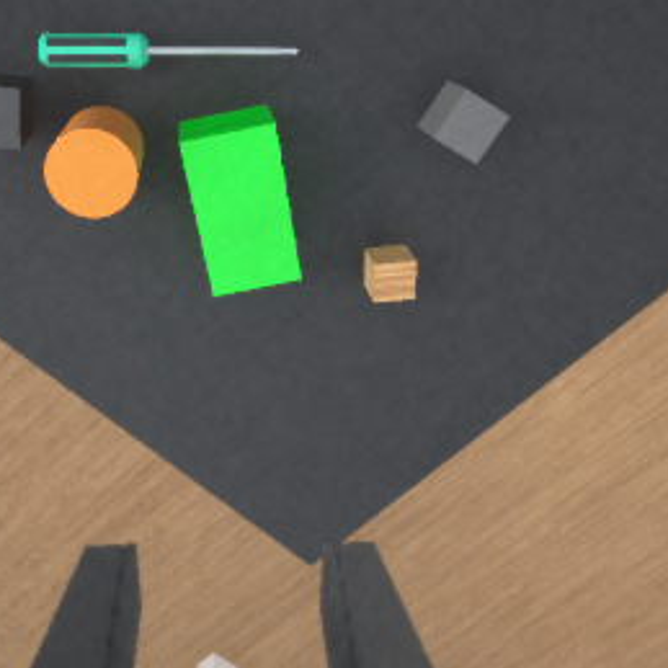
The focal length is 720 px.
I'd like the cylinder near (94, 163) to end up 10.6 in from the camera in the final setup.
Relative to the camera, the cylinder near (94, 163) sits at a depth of 12.8 in.
